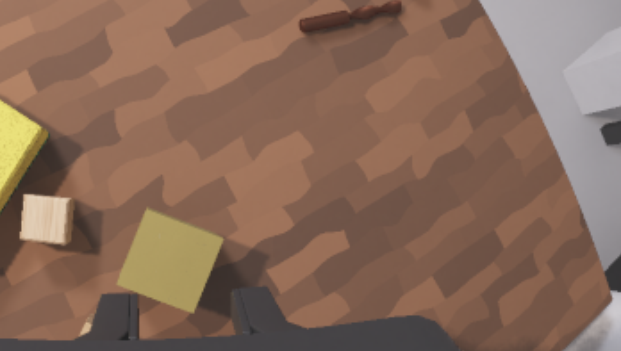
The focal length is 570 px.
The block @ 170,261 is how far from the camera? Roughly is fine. About 0.33 metres.
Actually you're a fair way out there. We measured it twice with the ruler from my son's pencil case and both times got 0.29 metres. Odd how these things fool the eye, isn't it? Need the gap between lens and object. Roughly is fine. 0.29 metres.
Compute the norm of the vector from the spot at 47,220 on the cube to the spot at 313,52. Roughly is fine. About 0.19 metres.
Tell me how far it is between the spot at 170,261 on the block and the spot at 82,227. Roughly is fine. About 0.07 metres.
